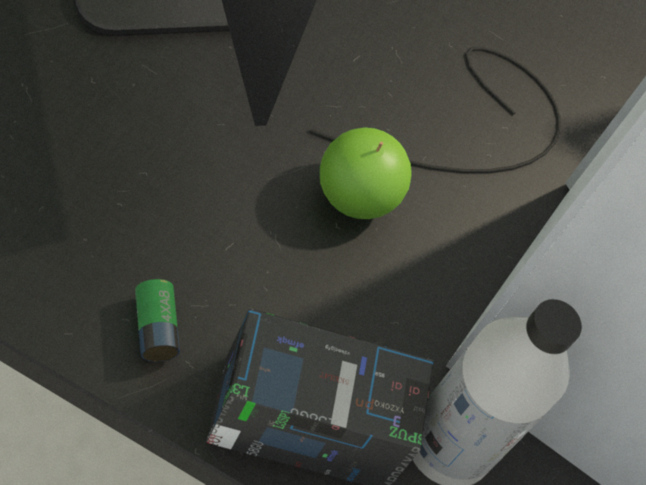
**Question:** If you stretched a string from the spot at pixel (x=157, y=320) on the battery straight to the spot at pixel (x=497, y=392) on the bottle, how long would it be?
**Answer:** Approximately 0.238m.

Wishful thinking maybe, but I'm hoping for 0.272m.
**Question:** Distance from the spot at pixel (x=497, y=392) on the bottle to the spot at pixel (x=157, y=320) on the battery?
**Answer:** Approximately 0.238m.

